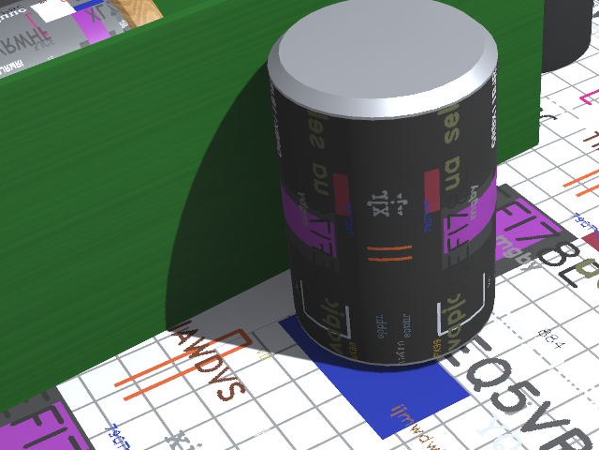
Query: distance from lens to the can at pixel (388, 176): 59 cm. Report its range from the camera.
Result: The stated value is 59 cm.
